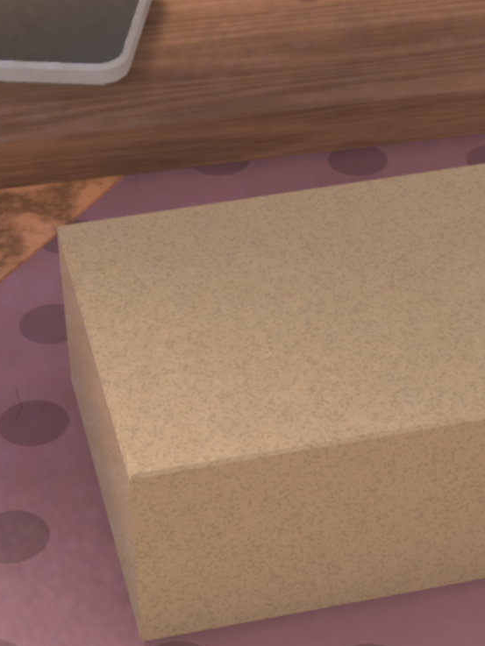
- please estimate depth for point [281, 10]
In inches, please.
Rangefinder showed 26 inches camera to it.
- It's 26 inches away.
